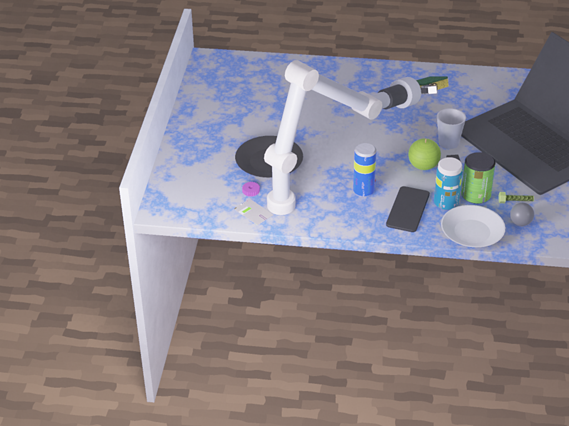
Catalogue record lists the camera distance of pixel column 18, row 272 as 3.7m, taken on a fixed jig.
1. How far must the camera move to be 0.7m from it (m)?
3m.
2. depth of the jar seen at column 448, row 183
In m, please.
About 2.85m.
